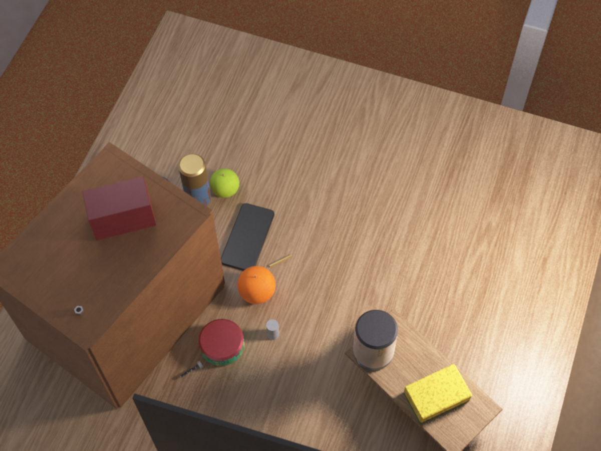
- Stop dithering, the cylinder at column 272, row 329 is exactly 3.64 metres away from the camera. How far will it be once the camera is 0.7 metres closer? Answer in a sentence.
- That would be 2.94 metres.
